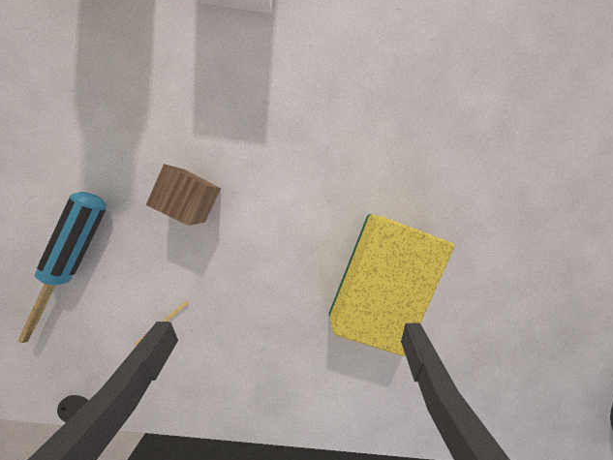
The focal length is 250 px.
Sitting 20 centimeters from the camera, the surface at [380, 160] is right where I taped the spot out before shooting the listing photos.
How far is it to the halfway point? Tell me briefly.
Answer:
That would be 10 centimeters.
